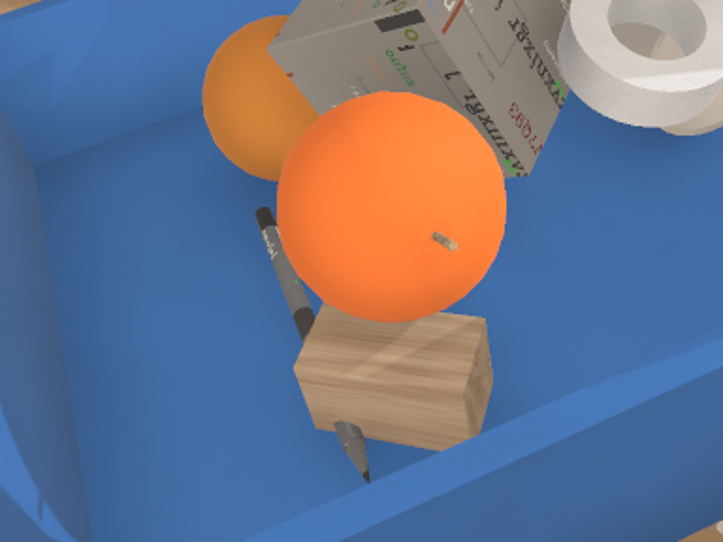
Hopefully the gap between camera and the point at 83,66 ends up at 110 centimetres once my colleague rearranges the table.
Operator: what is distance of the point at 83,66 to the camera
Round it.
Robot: Roughly 40 centimetres
